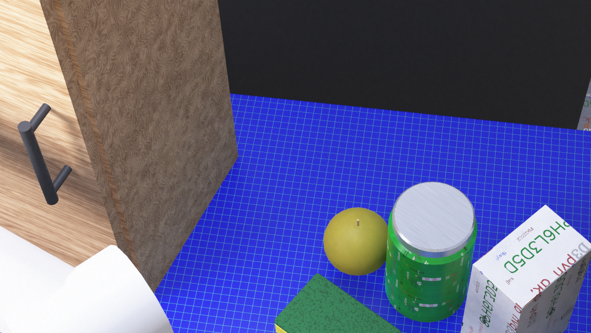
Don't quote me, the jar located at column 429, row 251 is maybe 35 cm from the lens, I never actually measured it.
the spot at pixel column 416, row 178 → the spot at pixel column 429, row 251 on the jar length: 23 cm
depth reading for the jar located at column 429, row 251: 112 cm
